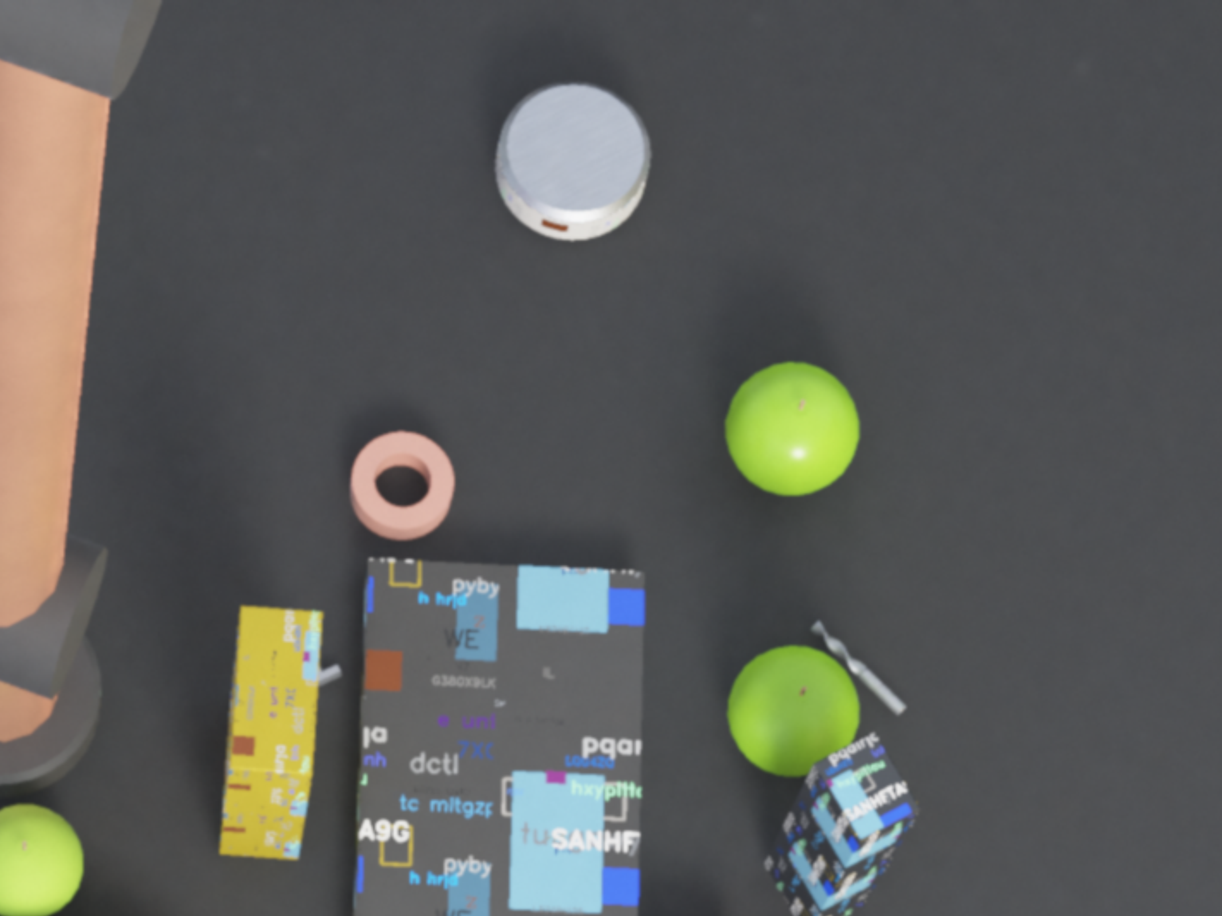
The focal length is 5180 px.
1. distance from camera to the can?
It's roughly 2.9 m from the lens.
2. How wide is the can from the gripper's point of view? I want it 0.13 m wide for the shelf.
Probably around 0.08 m.
